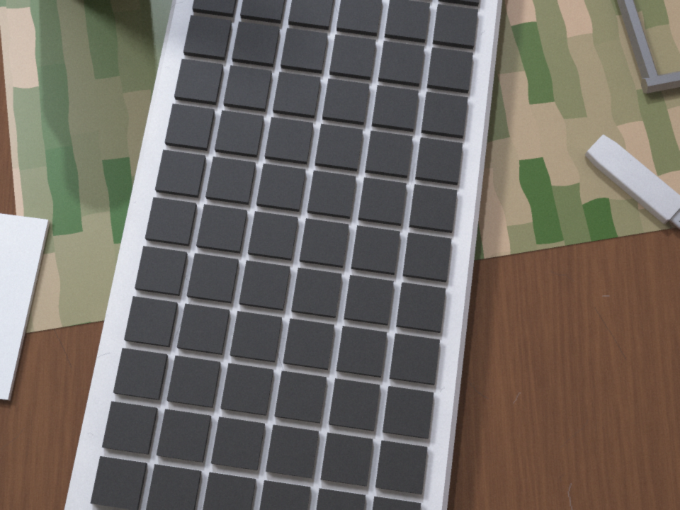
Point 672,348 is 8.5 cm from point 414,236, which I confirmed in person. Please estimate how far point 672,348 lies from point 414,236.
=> 8.5 cm
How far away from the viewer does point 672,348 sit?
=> 29.7 cm
